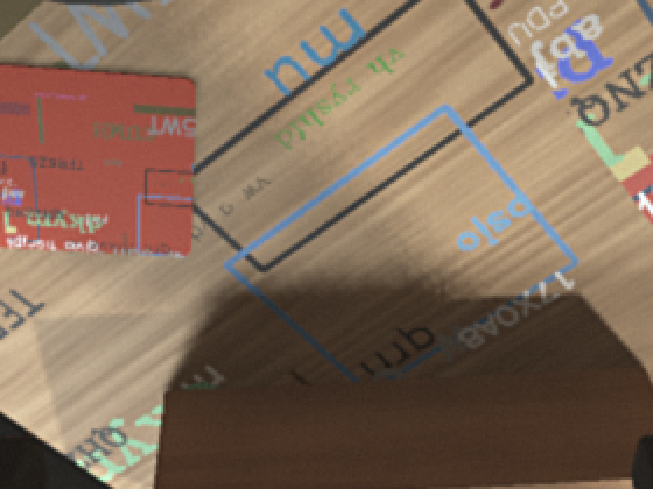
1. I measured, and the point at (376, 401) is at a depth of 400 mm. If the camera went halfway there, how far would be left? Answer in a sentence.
That would be 200 mm.
